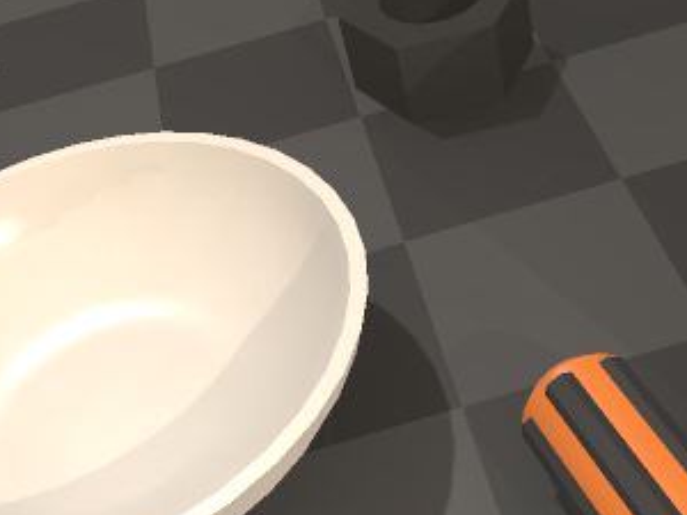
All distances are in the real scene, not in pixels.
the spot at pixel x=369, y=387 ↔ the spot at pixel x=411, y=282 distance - 1.1 inches
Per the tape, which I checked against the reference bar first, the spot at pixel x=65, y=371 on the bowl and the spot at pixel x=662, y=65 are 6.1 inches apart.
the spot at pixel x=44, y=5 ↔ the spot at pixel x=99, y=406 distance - 7 inches
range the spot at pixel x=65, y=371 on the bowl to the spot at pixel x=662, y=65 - 6.1 inches
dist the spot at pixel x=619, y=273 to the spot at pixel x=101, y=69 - 6.6 inches
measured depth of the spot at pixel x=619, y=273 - 9.2 inches
